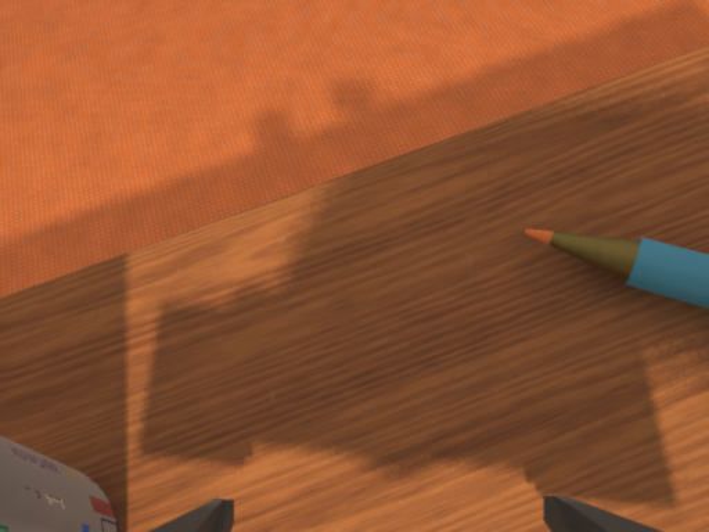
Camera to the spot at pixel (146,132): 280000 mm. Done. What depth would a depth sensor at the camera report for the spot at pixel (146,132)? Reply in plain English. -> That 280000 mm doesn't fit this picture. I'd estimate 1325 mm.
